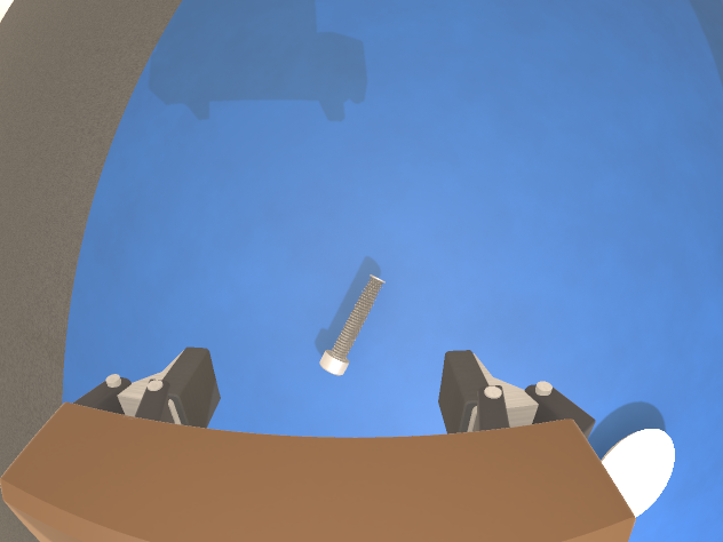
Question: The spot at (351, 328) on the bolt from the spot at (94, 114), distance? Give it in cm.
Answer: approx. 191.7 centimetres

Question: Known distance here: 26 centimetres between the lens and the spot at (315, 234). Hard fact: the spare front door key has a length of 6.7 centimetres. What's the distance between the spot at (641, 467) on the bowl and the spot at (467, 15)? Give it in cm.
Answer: approx. 42.6 centimetres

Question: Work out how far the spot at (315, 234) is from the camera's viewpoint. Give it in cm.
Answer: 26 centimetres

